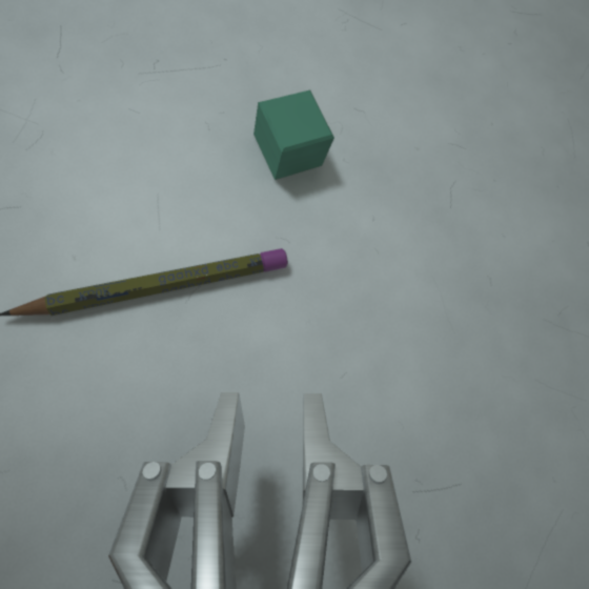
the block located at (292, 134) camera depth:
18.9 cm.
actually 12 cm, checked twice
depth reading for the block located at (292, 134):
12 cm.
